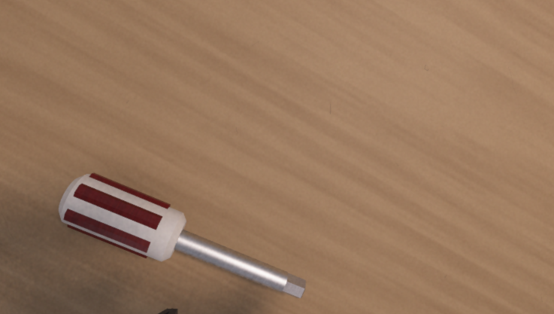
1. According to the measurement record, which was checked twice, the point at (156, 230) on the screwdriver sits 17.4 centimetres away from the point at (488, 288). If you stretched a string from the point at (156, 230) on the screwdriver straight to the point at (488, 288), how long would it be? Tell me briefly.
Straight line: 17.4 centimetres.
